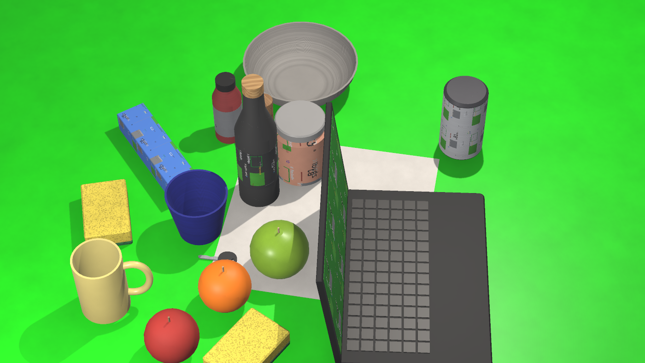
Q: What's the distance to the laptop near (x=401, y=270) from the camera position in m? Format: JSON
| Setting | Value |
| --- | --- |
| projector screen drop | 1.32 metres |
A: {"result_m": 1.85}
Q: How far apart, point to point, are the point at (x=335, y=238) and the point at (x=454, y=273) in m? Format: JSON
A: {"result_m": 0.19}
